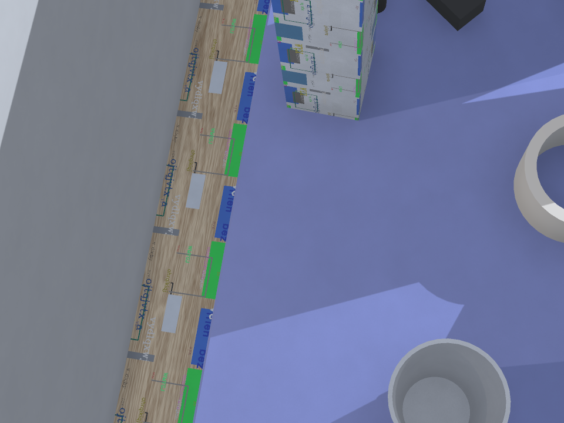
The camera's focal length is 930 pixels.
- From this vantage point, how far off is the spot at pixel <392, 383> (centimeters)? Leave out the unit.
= 63
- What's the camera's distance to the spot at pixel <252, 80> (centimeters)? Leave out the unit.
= 173.2
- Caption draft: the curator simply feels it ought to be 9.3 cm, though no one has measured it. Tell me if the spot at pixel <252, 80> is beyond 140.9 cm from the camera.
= yes
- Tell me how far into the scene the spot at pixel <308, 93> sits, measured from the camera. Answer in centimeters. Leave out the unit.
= 75.6
